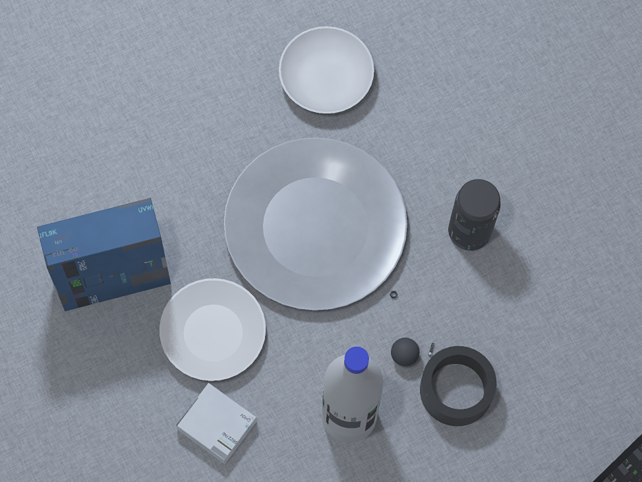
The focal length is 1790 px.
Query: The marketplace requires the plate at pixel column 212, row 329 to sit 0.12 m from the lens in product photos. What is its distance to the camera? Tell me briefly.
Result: Its depth is about 2.49 m.
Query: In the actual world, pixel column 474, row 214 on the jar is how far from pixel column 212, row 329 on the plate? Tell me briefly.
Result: That's roughly 0.4 m.
